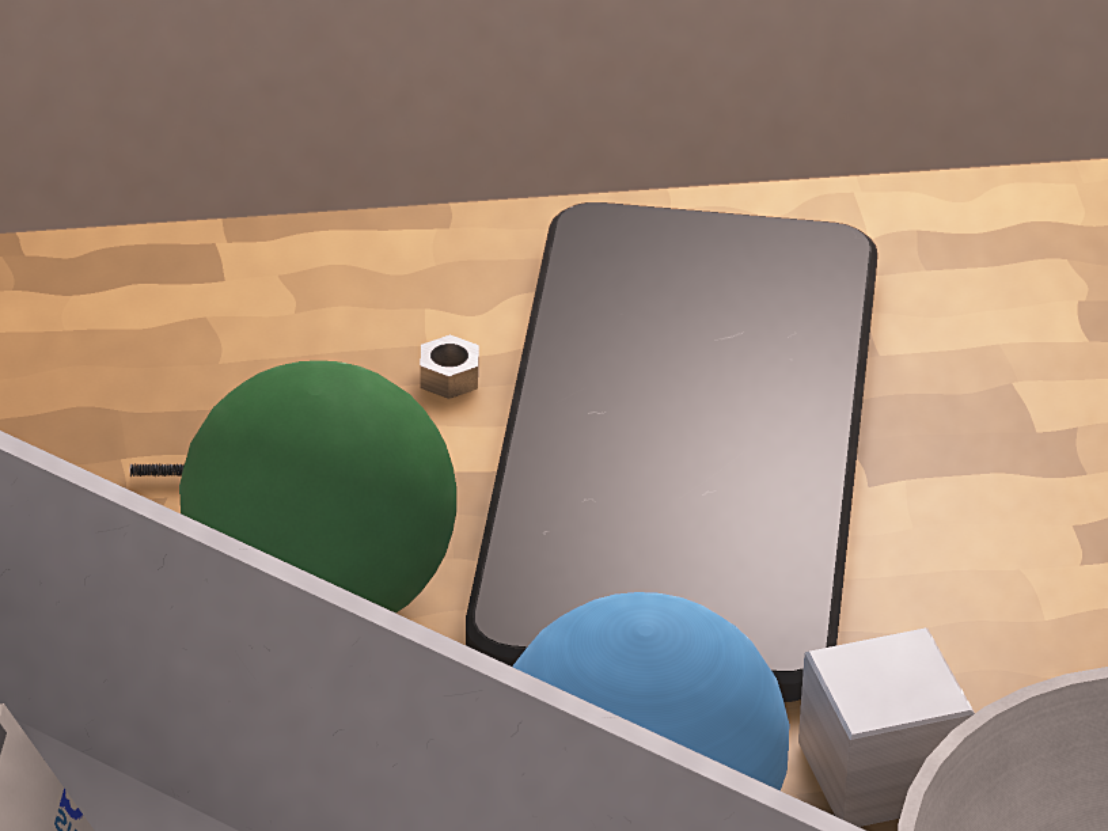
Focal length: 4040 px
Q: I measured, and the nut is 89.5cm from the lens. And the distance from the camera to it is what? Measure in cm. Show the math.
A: Depth = 89.5 cm (your figure)
There's nothing to calculate: the depth is 89.5 cm.
